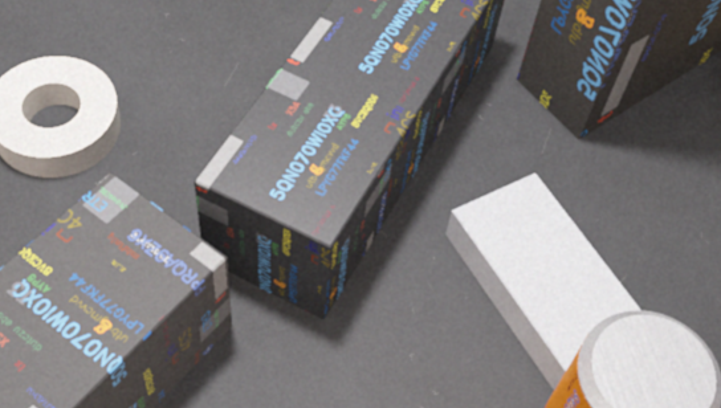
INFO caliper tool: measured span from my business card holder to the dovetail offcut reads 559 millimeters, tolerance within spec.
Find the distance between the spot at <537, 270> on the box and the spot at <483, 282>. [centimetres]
about 3.1 cm
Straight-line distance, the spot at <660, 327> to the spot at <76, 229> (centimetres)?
about 25.3 cm
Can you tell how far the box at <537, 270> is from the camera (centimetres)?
about 51.5 cm
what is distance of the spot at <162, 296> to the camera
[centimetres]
about 44.2 cm
